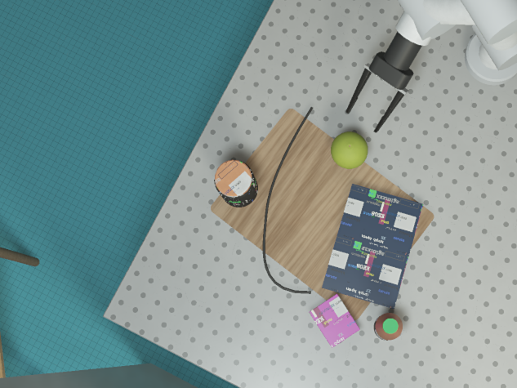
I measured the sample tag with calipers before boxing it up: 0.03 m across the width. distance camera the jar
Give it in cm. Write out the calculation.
Real size ≈ 7.7 cm
Endpoints: (219, 192), (253, 174)
Apparent size = √((253 - 219)² + (192 - 174)²) = 38 px
Focal length ≈ 900 px
Distance = focal length × real size / apparent size = 900 × 7.7 / 38 = 182.4 cm
